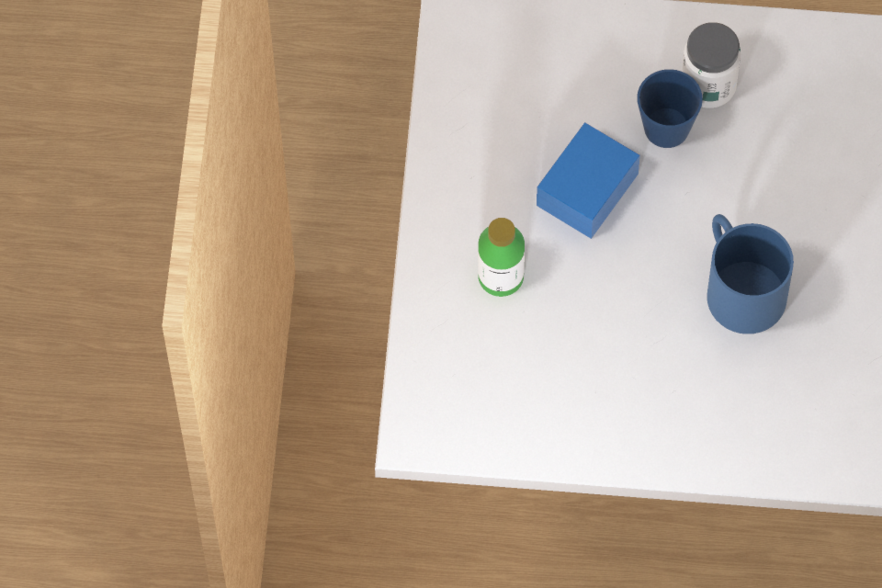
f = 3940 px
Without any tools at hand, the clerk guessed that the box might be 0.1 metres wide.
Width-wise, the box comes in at 0.08 metres.
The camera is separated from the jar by 4.48 metres.
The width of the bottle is 0.05 metres.
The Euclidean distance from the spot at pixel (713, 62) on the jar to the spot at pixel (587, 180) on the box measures 0.2 metres.
